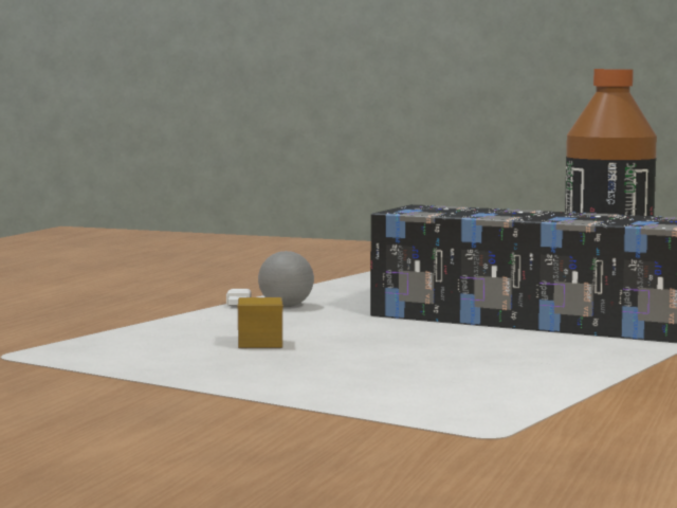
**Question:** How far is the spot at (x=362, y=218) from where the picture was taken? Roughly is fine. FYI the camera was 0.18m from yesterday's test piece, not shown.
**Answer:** That's 4.42m.

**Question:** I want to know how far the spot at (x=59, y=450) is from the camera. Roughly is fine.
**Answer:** Estimated at 0.61m.

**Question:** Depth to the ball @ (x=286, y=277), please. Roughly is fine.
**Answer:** 0.96m or so.

